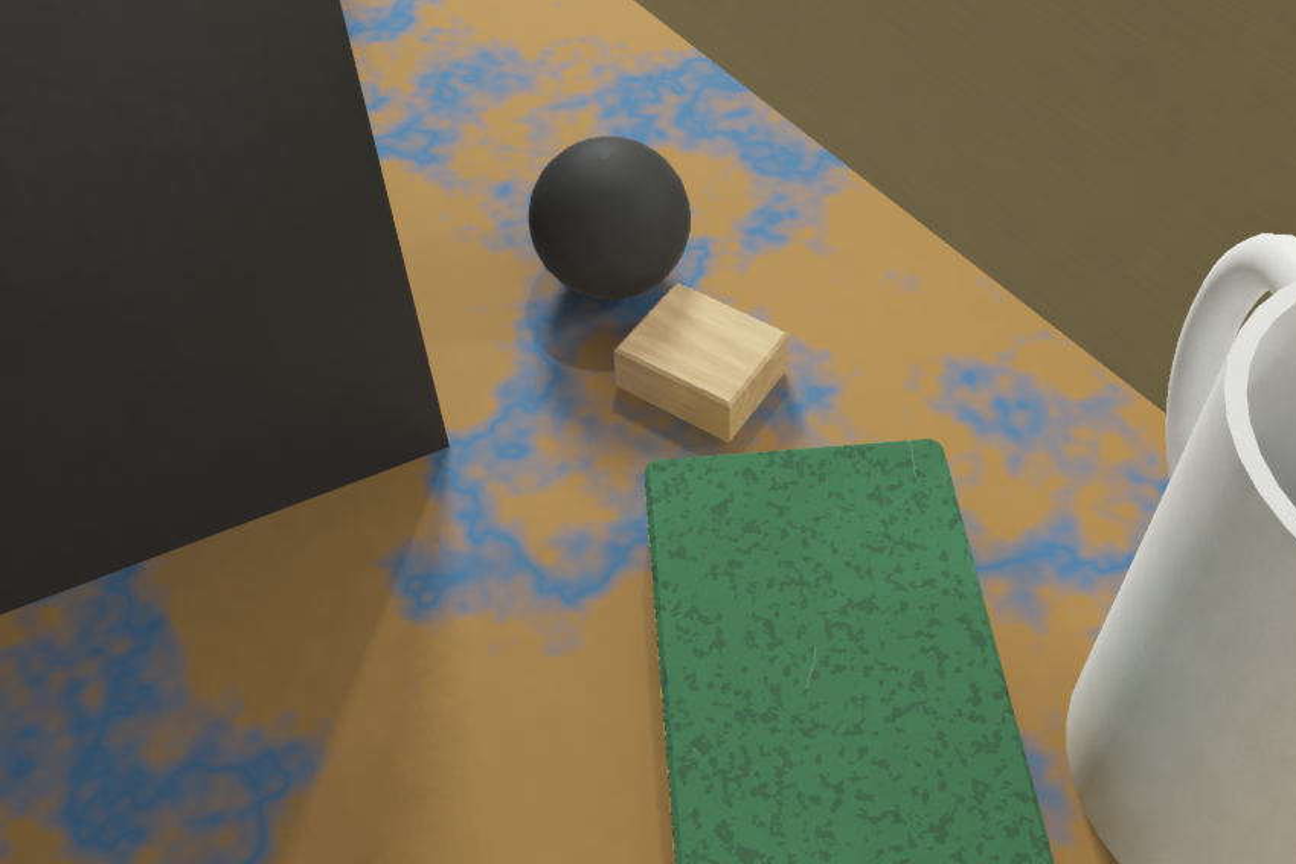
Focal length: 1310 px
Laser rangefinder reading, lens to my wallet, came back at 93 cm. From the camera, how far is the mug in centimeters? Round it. 18 cm
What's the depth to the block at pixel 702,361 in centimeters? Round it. 30 cm
